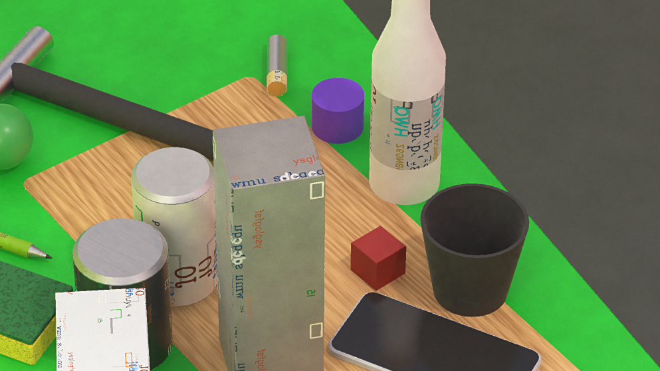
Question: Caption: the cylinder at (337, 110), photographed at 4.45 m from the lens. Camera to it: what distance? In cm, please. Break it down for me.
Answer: Depth ≈ 445.0 cm (your figure)
Answer: 445.0 cm
